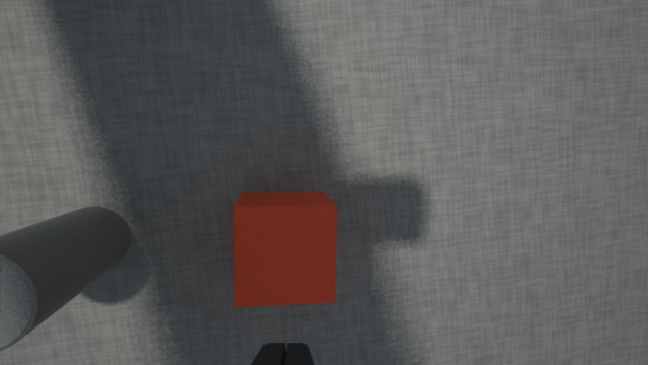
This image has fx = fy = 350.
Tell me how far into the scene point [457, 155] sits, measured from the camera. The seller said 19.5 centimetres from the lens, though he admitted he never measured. 23.2 centimetres
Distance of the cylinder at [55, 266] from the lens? 13.8 centimetres
